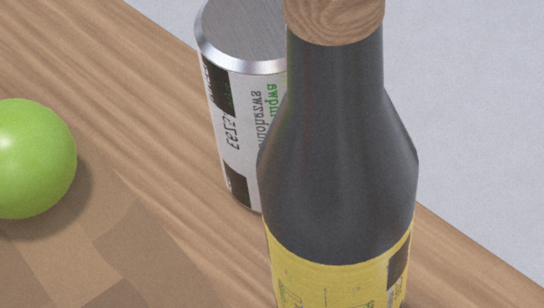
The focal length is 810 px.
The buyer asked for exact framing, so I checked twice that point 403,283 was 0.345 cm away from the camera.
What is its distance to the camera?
That 0.345 cm doesn't fit this picture. I'd estimate 0.345 meters.
